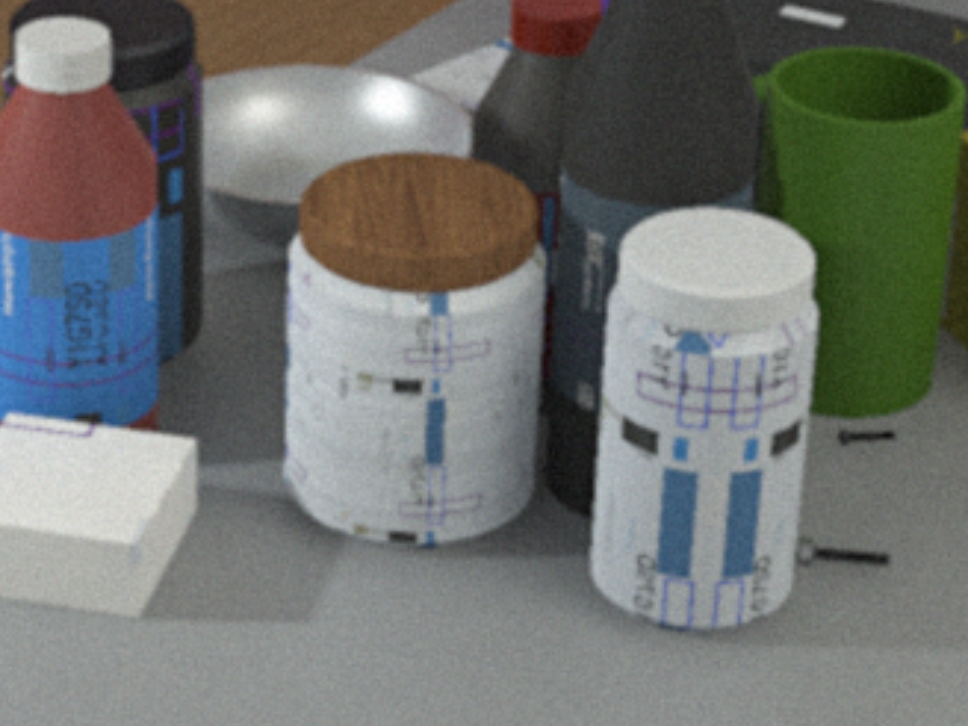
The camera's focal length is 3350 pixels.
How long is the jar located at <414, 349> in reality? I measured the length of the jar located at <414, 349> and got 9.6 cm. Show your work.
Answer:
Actual size = 9.6 cm (given)
No estimate is needed, so the answer is 9.6 cm.
